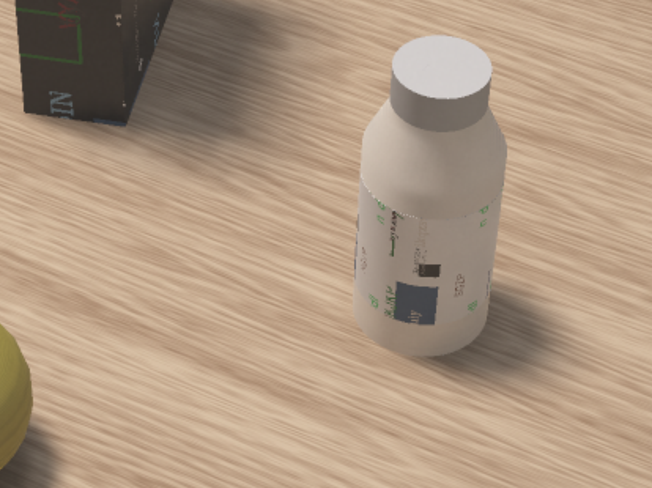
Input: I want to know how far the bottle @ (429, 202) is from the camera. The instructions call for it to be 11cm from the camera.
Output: Approximately 64.2cm
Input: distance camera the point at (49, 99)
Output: Approximately 76.3cm
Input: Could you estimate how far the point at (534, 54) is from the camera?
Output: Approximately 80.5cm
